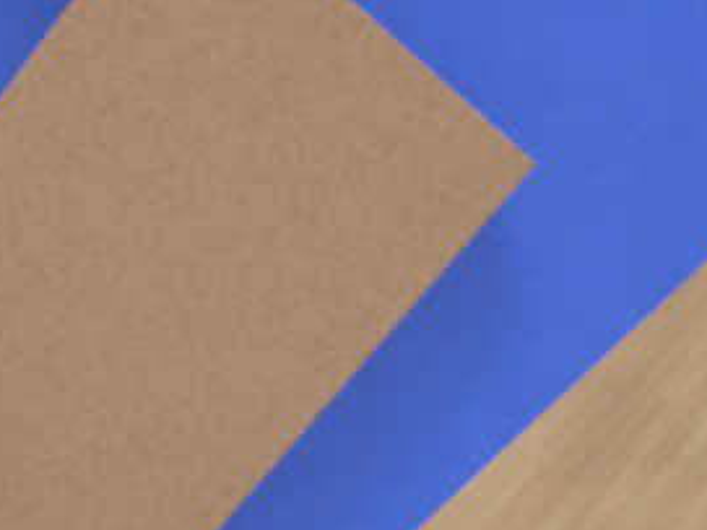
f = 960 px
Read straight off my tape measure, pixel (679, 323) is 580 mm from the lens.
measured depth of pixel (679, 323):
580 mm
